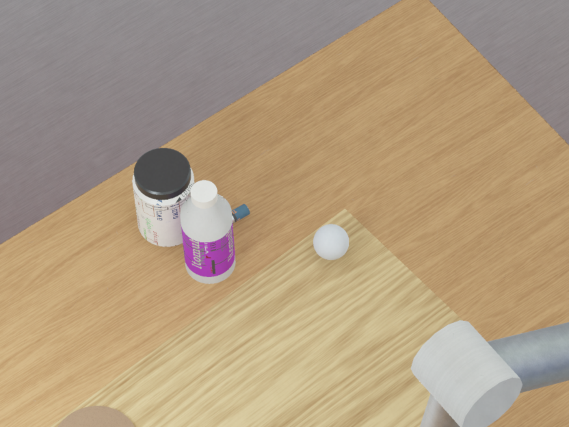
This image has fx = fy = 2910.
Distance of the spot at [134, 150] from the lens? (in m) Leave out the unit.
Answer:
4.52
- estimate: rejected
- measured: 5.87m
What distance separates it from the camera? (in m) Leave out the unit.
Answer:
5.87
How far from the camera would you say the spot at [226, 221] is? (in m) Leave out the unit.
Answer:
4.32
